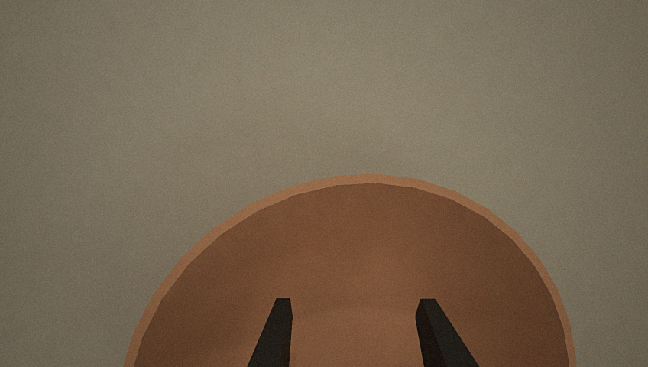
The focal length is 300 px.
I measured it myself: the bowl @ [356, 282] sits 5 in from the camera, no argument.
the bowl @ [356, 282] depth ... 5 in
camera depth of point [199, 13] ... 5 in
